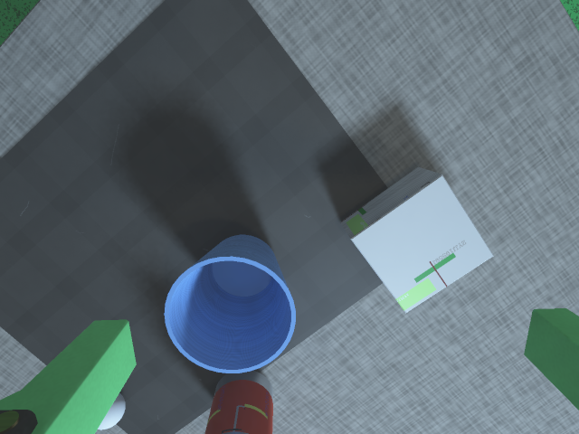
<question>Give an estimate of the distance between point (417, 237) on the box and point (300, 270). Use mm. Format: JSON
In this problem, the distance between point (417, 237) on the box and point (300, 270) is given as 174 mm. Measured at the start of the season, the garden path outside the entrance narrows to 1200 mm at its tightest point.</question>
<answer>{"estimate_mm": 174}</answer>
